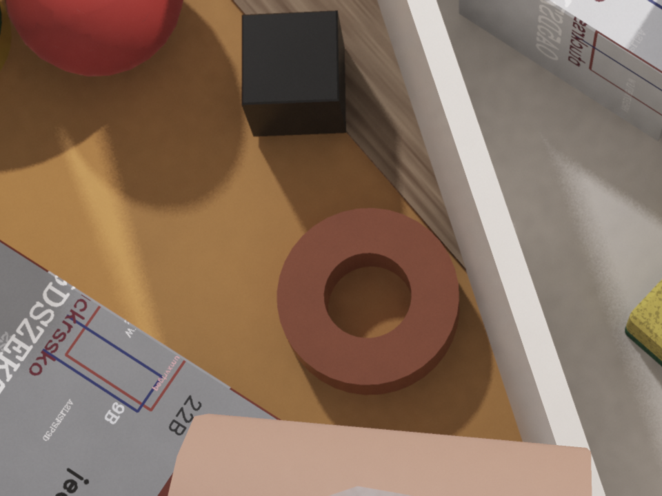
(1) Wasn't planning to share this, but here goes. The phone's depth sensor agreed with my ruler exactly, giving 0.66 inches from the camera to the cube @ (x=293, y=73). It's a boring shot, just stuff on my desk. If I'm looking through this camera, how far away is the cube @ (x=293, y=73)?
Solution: I think there's been a mix-up: it looks like 24.7 inches, not 0.66 inches.
